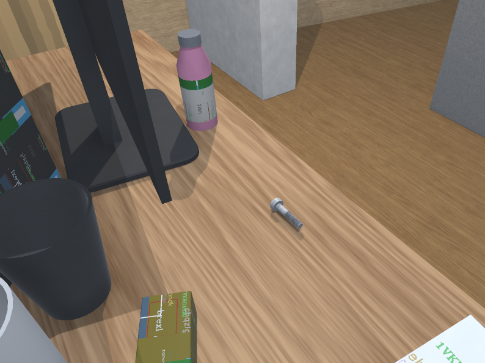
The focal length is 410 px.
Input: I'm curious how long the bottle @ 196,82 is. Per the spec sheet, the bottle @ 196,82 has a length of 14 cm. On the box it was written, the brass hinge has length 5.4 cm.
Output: 14 cm
